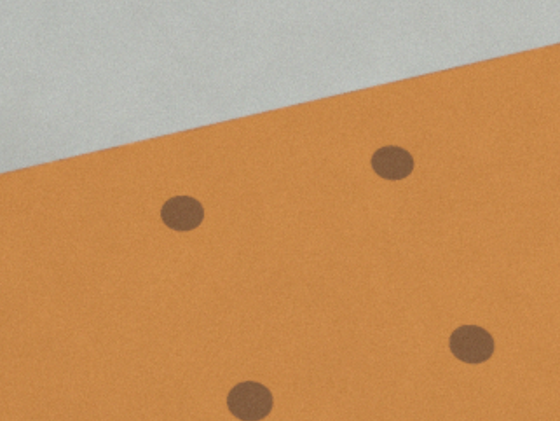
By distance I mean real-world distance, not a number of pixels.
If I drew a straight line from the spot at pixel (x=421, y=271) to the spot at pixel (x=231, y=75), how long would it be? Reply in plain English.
The 3D distance between the spot at pixel (x=421, y=271) and the spot at pixel (x=231, y=75) comes to 1170 mm.

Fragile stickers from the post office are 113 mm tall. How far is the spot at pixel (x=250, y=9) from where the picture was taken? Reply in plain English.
The distance between the lens and the spot at pixel (x=250, y=9) is 1527 mm.

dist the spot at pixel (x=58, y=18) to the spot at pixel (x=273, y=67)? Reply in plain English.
A straight line from the spot at pixel (x=58, y=18) to the spot at pixel (x=273, y=67) would be 177 mm long.

